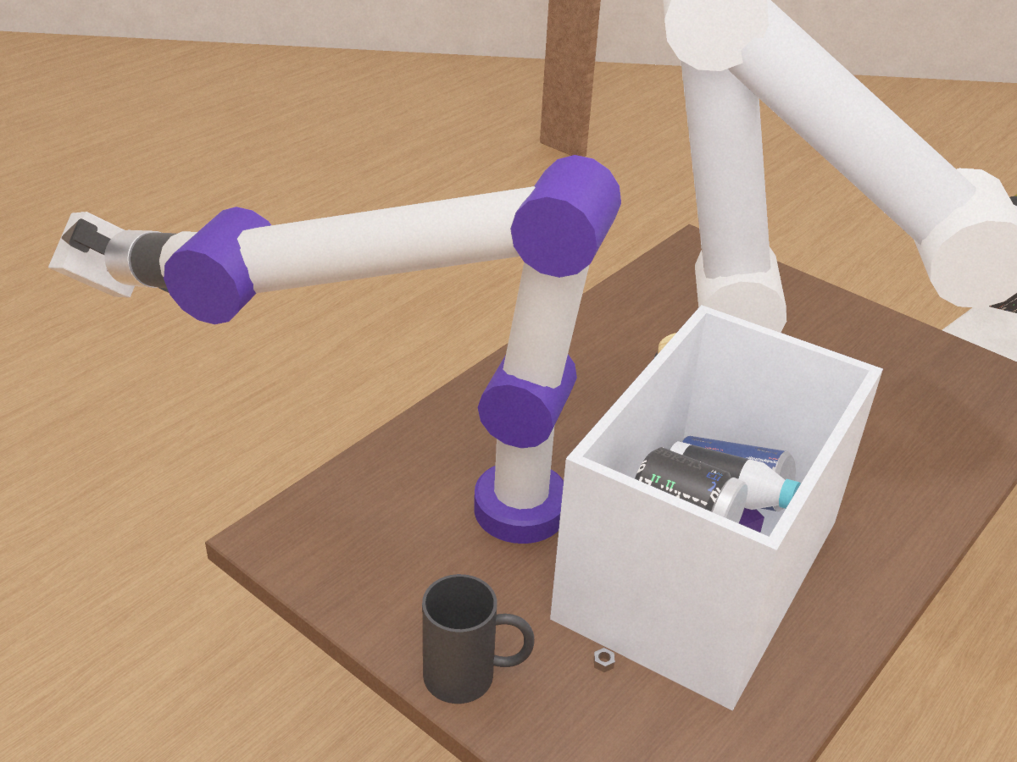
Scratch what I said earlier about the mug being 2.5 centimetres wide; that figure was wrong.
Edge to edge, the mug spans 9.9 centimetres.
